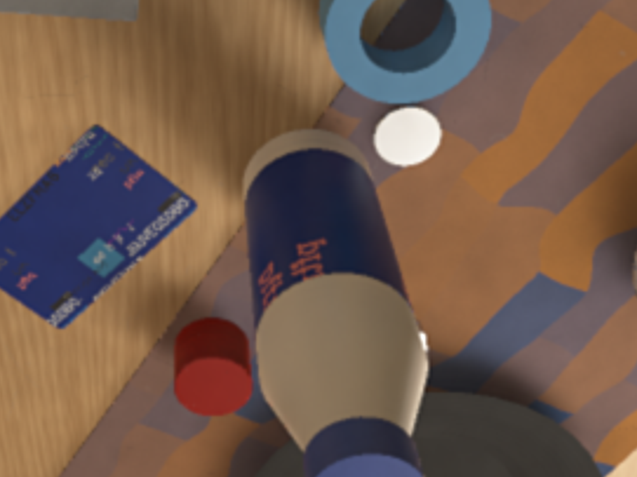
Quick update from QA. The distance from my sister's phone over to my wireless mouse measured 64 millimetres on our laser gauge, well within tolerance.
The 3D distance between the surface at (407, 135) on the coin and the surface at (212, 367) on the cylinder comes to 119 millimetres.
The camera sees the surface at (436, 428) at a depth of 456 millimetres.
